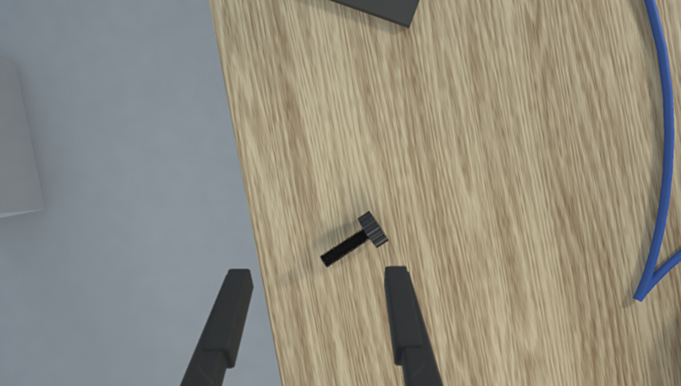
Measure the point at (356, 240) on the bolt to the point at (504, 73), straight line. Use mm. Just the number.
151

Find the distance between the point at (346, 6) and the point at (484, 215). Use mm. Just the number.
173

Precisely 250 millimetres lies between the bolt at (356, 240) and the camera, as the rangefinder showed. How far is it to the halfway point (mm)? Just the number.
125

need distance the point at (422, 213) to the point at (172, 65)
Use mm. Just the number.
1116

